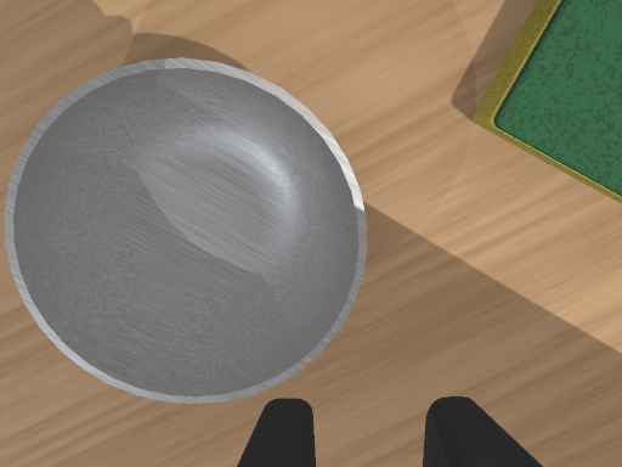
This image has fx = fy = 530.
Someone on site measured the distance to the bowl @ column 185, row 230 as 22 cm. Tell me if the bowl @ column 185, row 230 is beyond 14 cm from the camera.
yes
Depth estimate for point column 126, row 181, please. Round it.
21 cm
